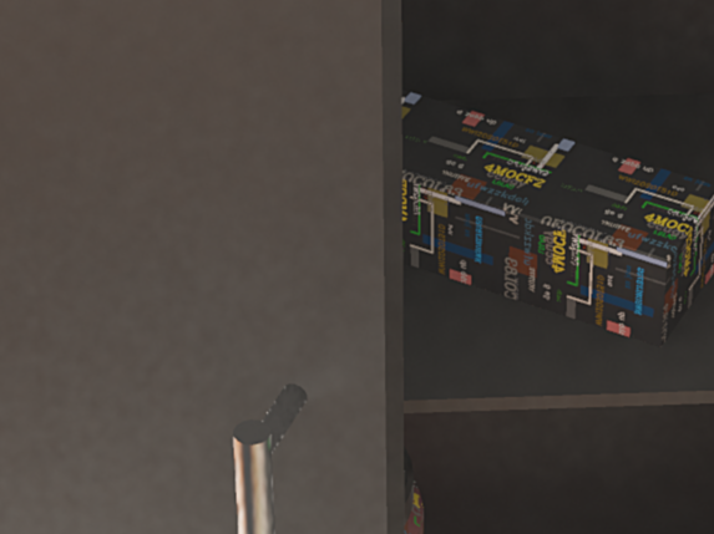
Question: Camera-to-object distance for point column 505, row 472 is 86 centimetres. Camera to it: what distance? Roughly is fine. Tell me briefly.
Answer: No need to estimate: it's 86 centimetres.

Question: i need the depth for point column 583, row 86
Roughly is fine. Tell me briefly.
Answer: 77 centimetres.

